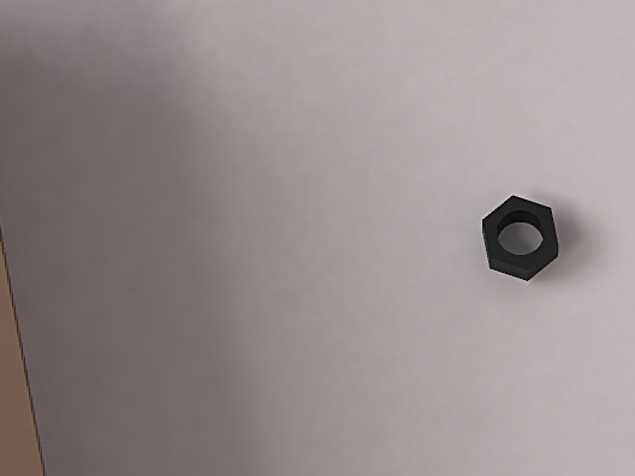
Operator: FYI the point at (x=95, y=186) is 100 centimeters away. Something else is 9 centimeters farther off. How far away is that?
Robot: That comes to 109 centimeters.
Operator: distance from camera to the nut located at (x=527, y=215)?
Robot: The camera sees the nut located at (x=527, y=215) at a depth of 99.3 centimeters.
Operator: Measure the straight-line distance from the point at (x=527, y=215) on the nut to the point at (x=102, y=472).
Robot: The vector from the point at (x=527, y=215) on the nut to the point at (x=102, y=472) has a length of 7.4 centimeters.
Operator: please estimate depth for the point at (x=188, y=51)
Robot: The distance from the camera to the point at (x=188, y=51) is 100.7 centimeters.
